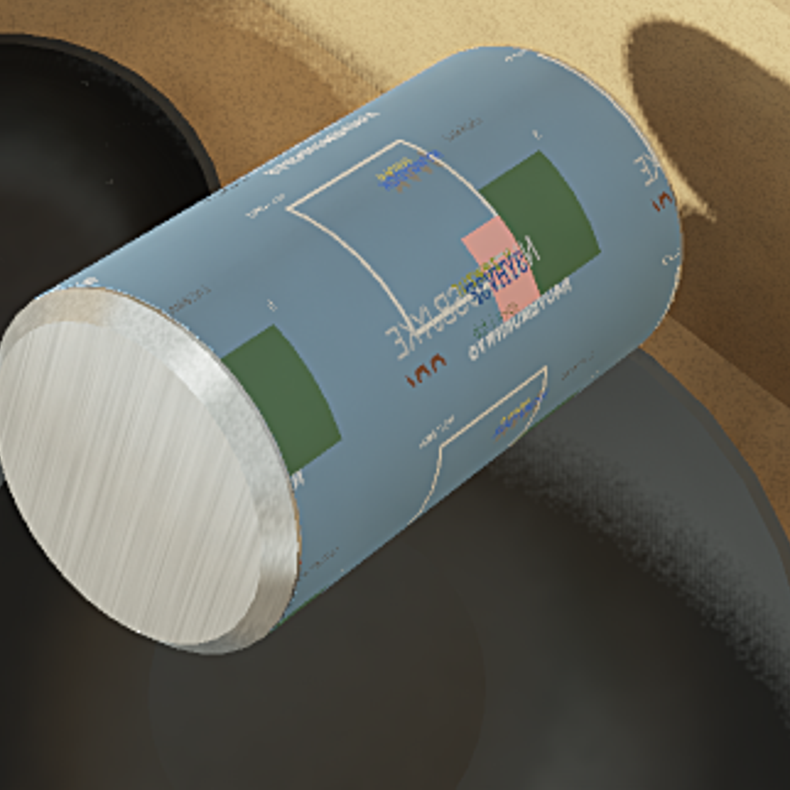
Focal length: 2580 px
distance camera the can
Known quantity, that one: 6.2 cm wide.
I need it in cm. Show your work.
True span ~ 6.2 cm (from the question)
Opposite edges: (246, 174), (439, 502)
Span in the image = sqrt((439 - 246)**2 + (502 - 174)**2) = 381 px
Depth = focal length * true span / span in the image = 2580 * 6.2 / 381 = 42.0 cm
